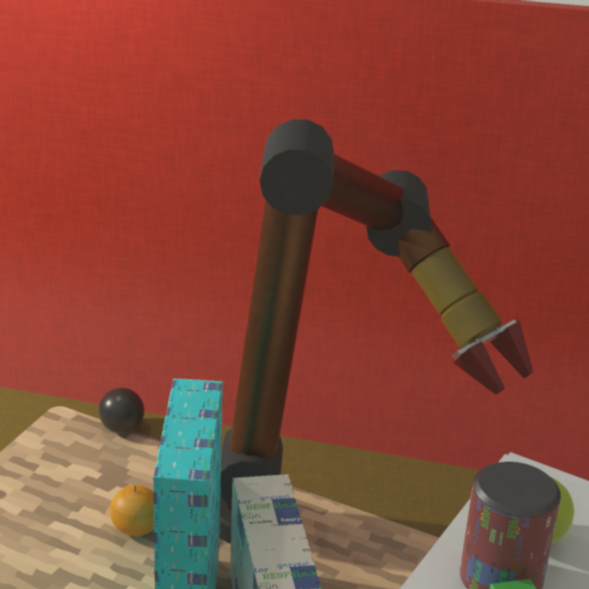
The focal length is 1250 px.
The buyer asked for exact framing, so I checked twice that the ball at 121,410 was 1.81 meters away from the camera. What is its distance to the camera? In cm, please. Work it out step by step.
Distance from the camera ~ 181.0 cm (as stated)
So the depth is 181.0 cm.
